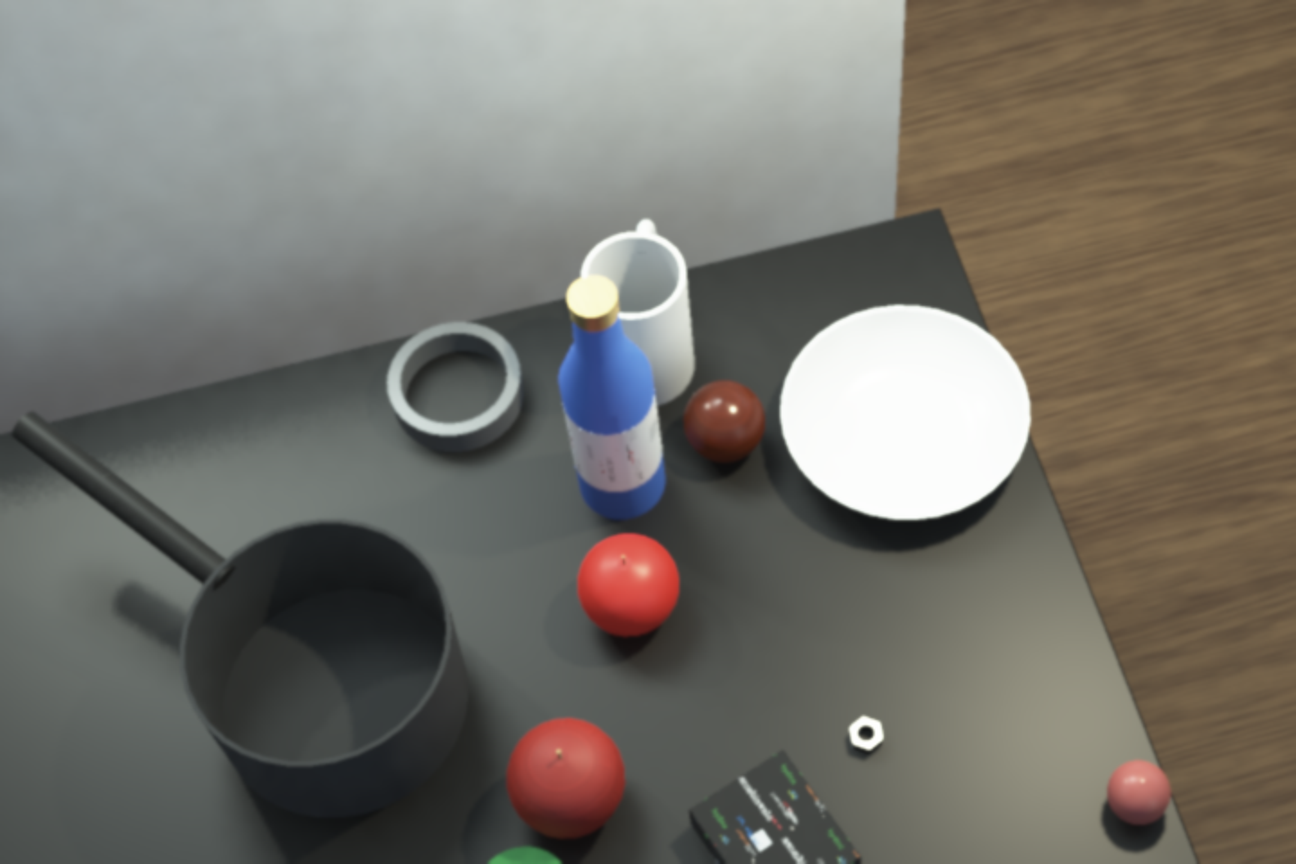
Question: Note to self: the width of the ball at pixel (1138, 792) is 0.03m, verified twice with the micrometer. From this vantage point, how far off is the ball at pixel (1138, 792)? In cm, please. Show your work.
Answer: Real size ≈ 3.0 cm (from the question)
Edges: (1107, 792), (1169, 792)
Size in pixels = 1169 − 1107 = 62 px
Focal length ≈ 2190 px
Depth = focal length × real size / size in pixels = 2190 × 3.0 / 62 = 106.0 cm
